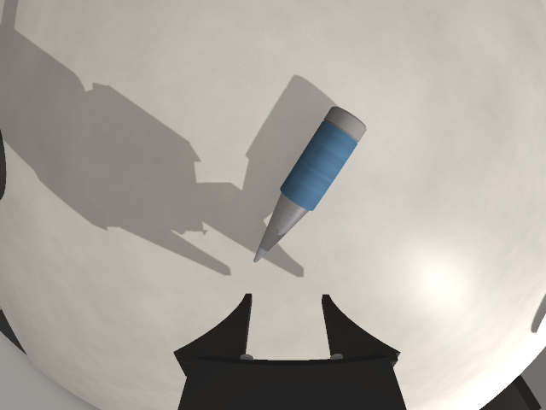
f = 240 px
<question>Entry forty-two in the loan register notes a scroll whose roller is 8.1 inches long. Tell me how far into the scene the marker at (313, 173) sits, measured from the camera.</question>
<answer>3.9 inches.</answer>
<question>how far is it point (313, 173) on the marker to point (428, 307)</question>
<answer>5.8 inches.</answer>
